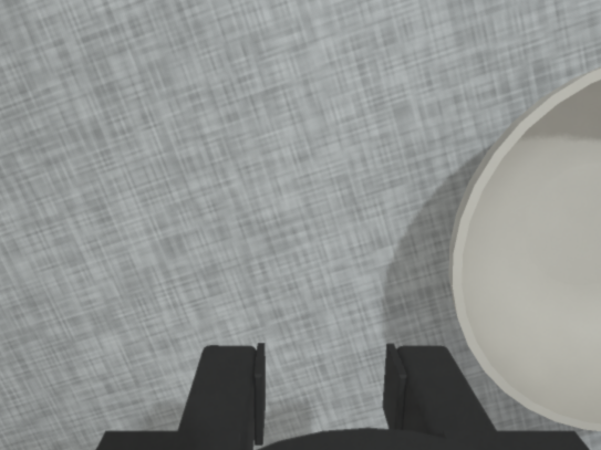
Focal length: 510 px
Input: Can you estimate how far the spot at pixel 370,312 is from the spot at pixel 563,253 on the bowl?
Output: 8 centimeters
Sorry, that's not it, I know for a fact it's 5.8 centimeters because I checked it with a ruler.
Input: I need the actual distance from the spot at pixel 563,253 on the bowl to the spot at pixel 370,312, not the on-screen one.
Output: 5.8 centimeters
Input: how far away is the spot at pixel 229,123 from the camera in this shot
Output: 14.1 centimeters
